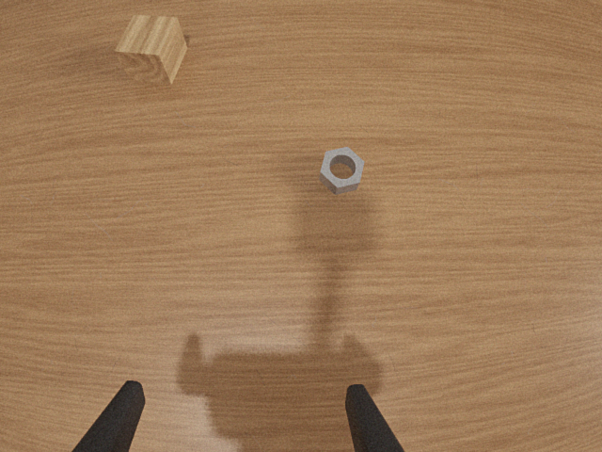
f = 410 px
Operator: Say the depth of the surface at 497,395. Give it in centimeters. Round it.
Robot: 23 cm
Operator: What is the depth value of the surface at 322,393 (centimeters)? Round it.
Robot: 23 cm
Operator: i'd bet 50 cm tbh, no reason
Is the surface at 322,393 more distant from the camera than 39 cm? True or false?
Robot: false
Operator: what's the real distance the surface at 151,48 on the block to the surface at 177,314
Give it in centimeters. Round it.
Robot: 18 cm
